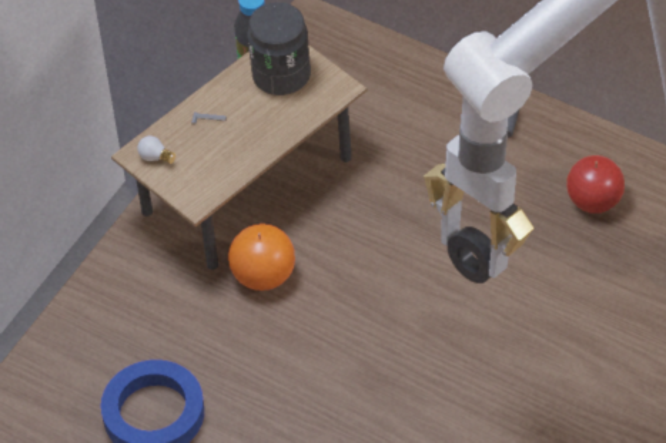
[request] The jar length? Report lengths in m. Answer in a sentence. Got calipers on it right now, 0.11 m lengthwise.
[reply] The stated value is 0.11 m.
